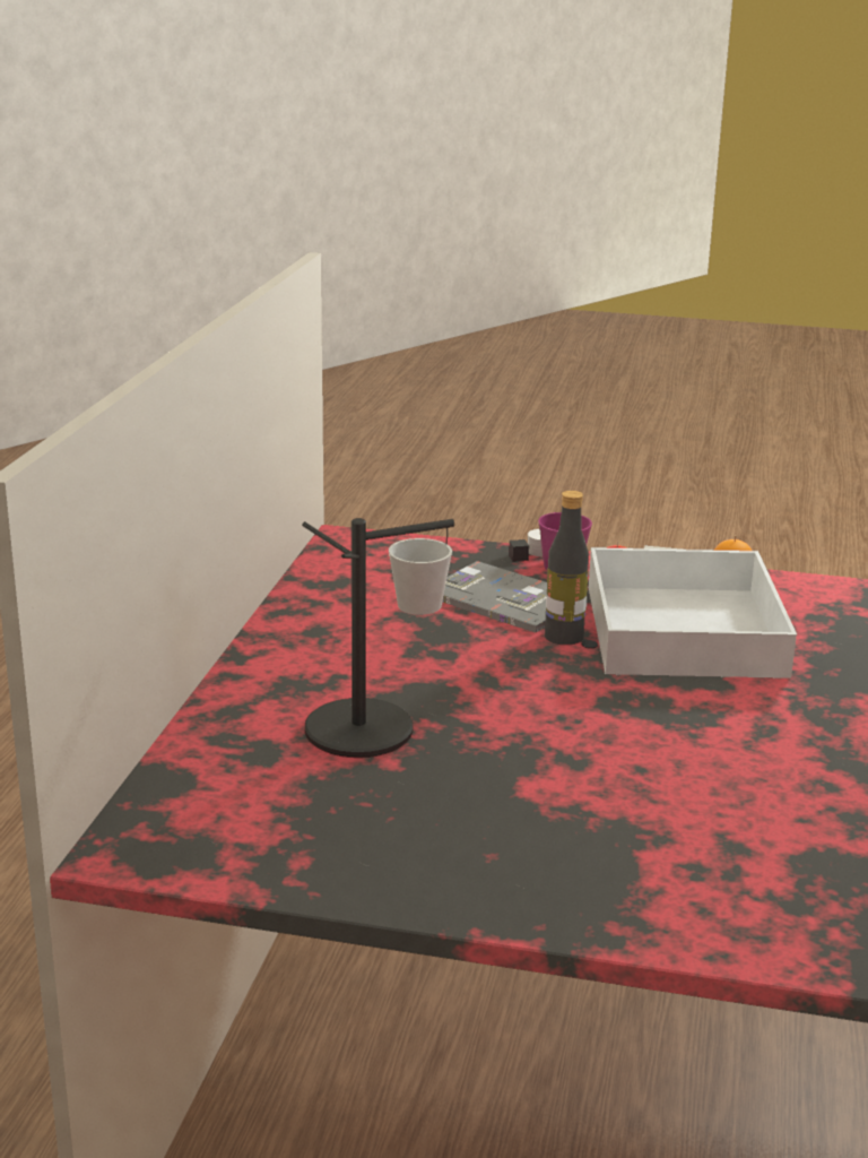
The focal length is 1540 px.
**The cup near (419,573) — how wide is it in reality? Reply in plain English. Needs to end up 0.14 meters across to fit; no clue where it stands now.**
It's about 0.07 meters across.

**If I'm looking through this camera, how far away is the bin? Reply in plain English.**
It's about 2.44 meters away.

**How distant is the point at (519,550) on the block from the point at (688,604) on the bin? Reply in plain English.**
About 0.31 meters, straight-line.

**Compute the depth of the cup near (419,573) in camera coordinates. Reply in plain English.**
1.95 meters or so.

